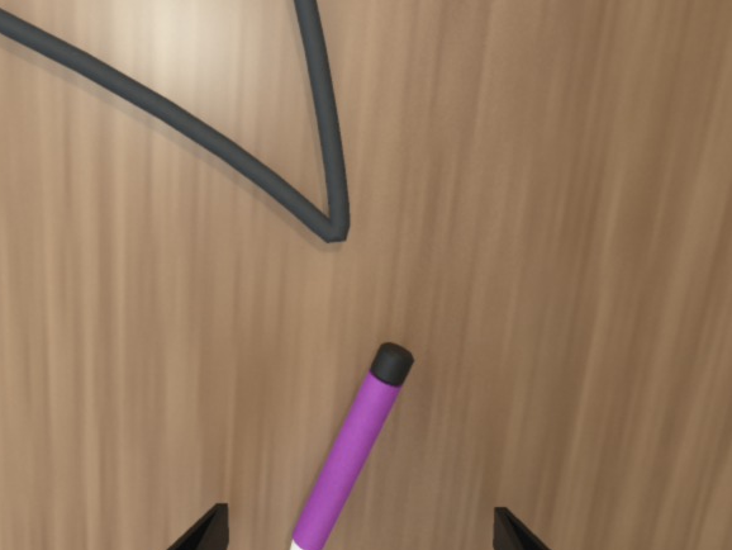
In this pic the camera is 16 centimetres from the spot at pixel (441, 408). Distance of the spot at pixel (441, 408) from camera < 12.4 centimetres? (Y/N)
N
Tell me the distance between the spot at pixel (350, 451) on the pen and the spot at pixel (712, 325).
10.8 centimetres
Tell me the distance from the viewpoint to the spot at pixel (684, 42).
13.9 centimetres
